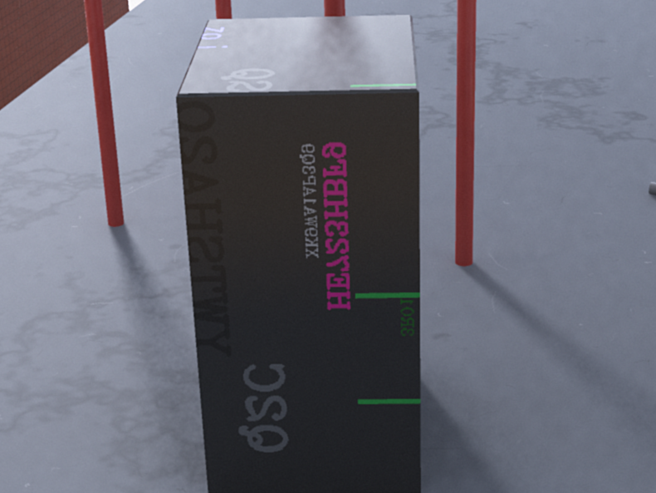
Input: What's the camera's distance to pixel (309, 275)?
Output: About 37.9 cm from the camera.
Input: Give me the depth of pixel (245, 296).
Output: It's roughly 38.3 cm from the lens.
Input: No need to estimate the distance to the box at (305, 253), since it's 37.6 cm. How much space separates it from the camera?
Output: The camera is 37.6 cm from the box at (305, 253).
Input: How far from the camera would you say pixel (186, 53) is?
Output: The depth is 83.5 cm.
